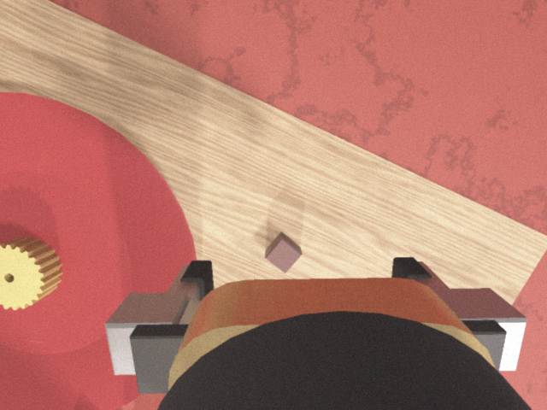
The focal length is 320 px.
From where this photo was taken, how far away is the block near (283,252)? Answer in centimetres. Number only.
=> 23.4
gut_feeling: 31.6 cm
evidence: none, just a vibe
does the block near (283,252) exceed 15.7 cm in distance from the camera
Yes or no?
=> Yes.
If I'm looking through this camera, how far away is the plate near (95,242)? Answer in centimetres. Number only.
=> 24.9
